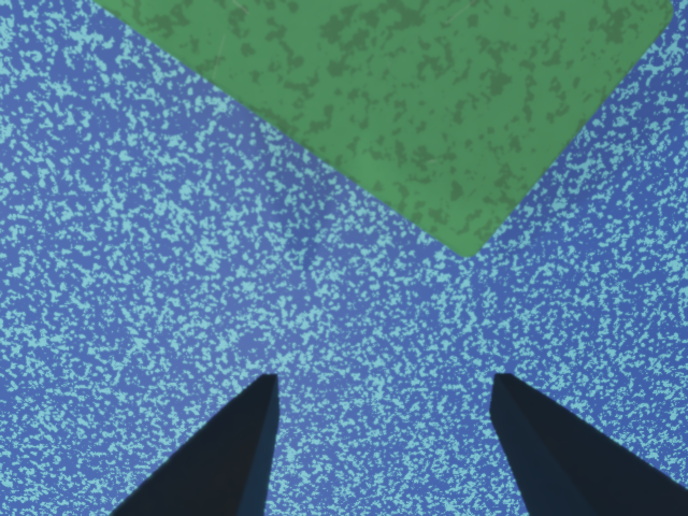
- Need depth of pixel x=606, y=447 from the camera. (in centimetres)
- 7.2 cm.
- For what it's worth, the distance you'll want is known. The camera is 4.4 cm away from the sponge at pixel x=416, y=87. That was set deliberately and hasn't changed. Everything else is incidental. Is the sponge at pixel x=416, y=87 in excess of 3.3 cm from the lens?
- Yes.
